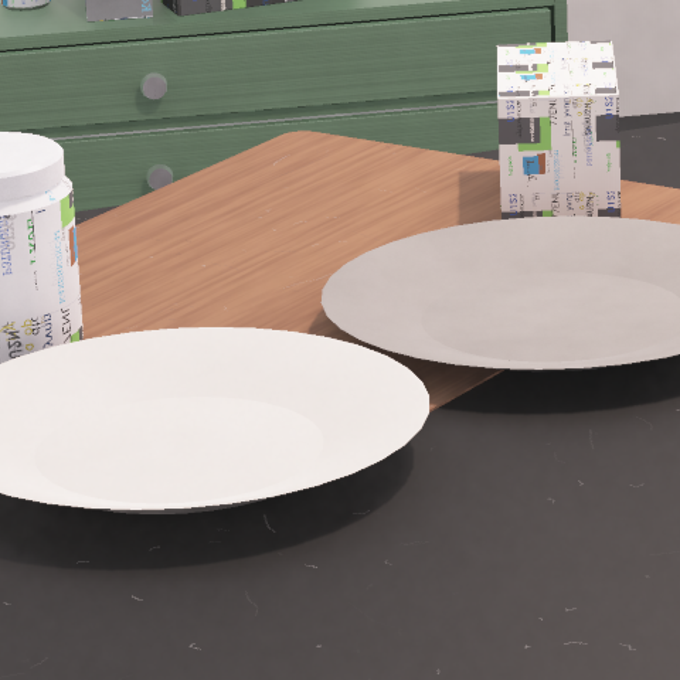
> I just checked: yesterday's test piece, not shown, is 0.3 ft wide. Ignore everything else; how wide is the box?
roughly 0.2 ft
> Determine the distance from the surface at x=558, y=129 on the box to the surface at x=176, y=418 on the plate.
roughly 1.1 ft
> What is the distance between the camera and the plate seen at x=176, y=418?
roughly 5.7 ft
